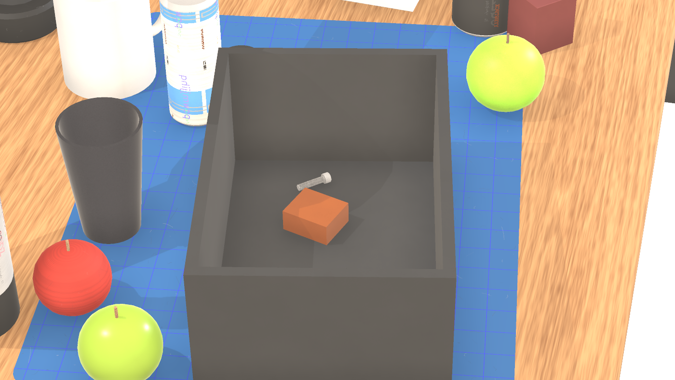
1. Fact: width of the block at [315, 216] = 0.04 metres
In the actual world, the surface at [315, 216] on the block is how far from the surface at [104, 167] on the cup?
Approx. 0.15 metres
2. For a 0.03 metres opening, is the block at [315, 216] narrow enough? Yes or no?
No
